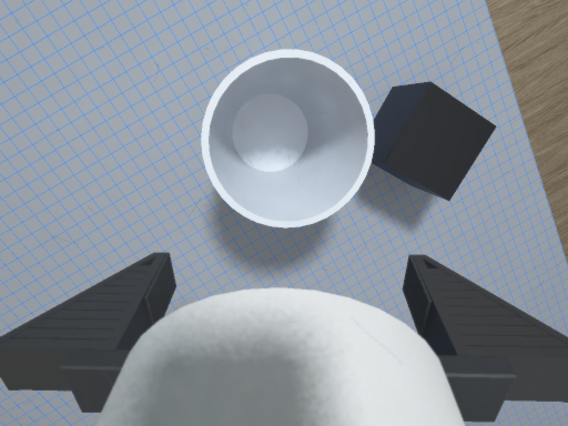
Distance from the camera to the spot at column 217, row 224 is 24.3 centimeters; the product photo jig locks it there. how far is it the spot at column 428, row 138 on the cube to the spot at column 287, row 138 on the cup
8.2 centimeters
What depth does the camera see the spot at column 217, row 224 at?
24.3 centimeters
